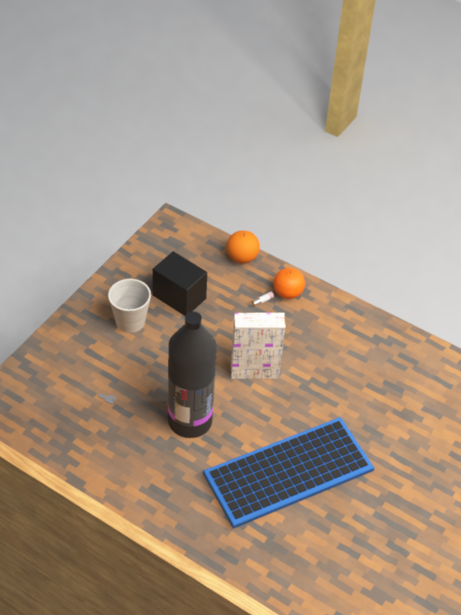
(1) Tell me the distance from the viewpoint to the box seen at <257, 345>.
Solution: 2.26 m
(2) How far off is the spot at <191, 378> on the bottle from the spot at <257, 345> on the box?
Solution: 0.21 m
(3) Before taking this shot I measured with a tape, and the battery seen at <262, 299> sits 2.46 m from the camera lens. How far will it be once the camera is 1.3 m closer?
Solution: 1.16 m
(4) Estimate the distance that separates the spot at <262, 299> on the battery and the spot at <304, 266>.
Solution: 0.97 m
